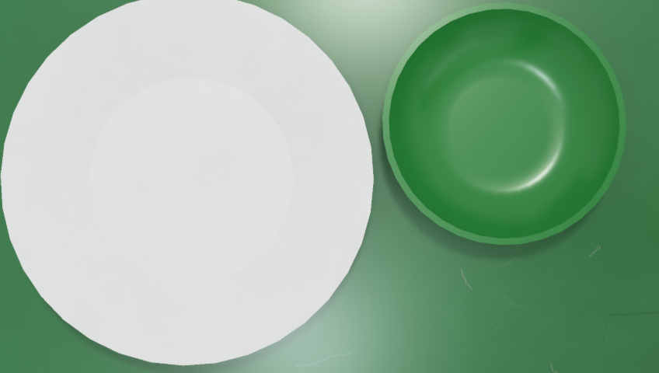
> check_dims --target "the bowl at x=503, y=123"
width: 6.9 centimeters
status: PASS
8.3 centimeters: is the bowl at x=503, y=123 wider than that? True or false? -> false
